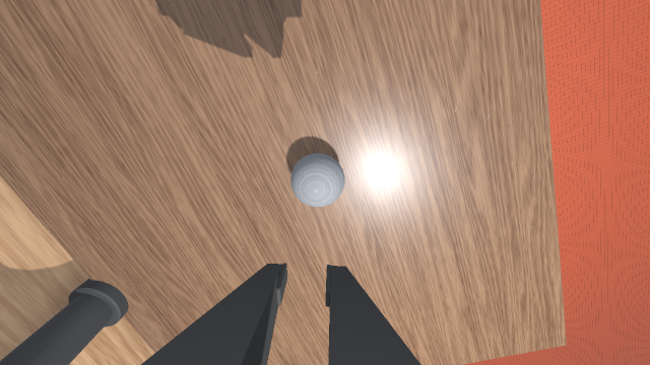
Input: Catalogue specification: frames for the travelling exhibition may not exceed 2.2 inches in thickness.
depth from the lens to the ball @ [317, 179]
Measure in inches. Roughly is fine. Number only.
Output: 11
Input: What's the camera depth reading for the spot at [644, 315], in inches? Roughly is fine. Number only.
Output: 48
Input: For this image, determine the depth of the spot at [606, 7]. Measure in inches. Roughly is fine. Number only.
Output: 31
